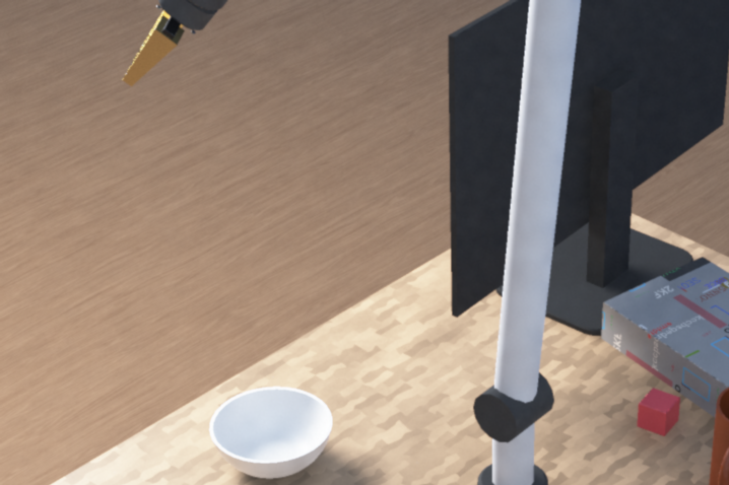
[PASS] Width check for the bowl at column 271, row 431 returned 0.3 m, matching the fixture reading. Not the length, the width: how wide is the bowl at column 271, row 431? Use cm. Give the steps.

Real size: about 30.0 cm (as stated)
No estimate is needed, so the answer is 30.0 cm.
